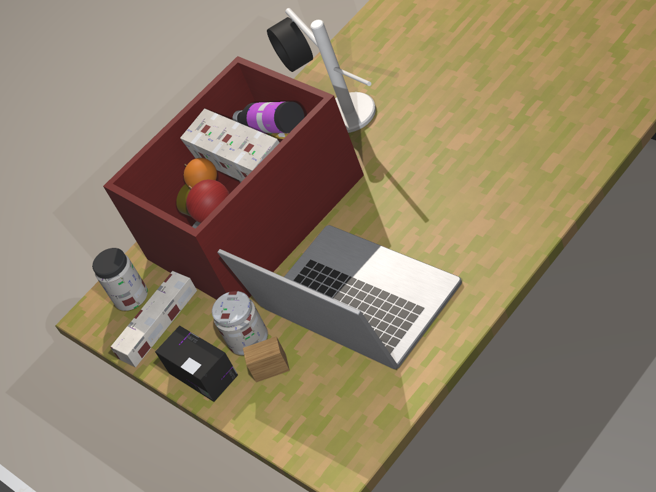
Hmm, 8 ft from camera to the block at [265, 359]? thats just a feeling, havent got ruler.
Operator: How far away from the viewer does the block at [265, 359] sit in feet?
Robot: I'd say 7.3 ft.
